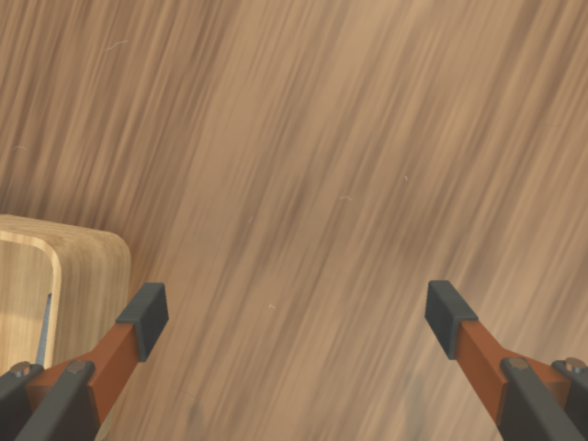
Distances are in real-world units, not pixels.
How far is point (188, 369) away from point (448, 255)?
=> 15.9 cm
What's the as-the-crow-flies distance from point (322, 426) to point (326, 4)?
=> 22.7 cm
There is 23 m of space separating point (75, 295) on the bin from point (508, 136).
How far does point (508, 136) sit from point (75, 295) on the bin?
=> Roughly 22.7 cm. The 23 m figure must have the wrong number or unit.
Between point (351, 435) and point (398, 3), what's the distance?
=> 22.8 cm
